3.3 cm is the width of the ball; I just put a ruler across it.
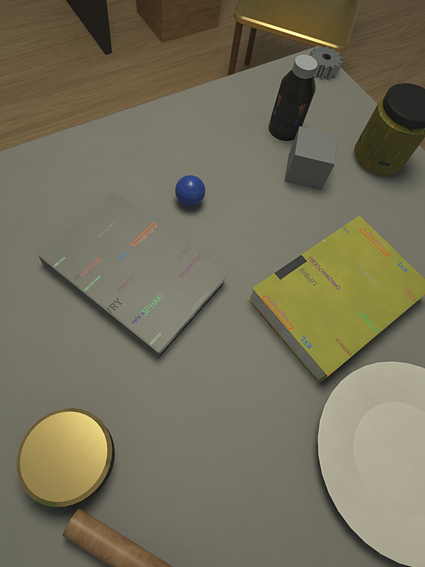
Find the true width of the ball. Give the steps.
Physical size: about 3.3 cm (as stated)
Answer: 3.3 cm
